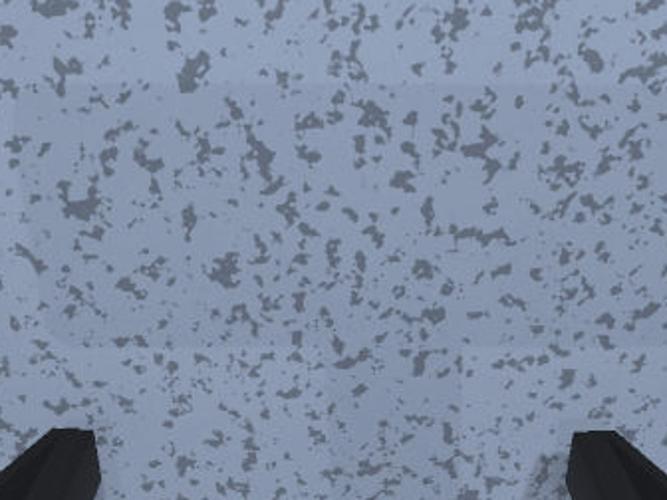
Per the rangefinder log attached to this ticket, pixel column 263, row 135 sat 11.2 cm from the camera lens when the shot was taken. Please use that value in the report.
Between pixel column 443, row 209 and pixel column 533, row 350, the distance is 2.6 cm.
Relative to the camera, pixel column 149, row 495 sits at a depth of 13.2 cm.
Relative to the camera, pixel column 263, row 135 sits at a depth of 11.2 cm.
